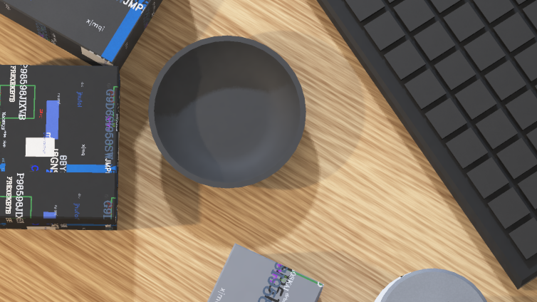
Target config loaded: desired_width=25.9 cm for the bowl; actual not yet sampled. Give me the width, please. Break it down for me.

Distance: about 112.3 cm
Opposite edges: (172, 56), (281, 166)
Size in the image = sqrt((281 - 172)^2 + (166 - 56)^2) = 155 px
Focal length: about 2150 px
Actual size = distance * size in the image / focal length = 112.3 * 155 / 2150 = 8.1 cm
